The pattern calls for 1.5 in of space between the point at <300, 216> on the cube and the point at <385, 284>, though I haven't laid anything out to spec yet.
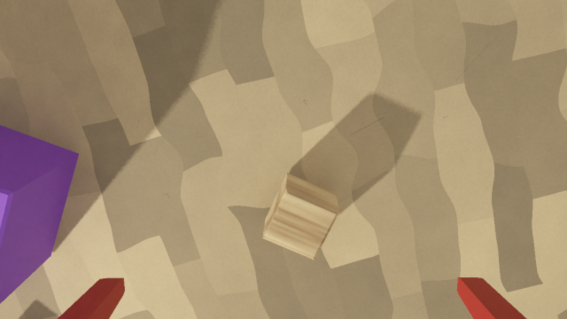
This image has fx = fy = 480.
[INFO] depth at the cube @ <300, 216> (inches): 6.8
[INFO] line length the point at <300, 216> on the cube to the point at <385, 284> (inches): 2.3
